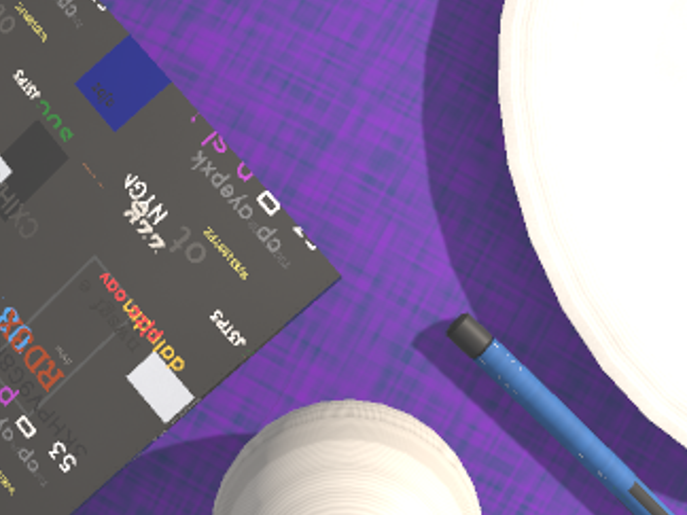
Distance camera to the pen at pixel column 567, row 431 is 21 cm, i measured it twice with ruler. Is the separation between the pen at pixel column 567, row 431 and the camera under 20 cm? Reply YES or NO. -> NO
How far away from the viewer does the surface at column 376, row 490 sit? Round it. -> It's 15 cm away.
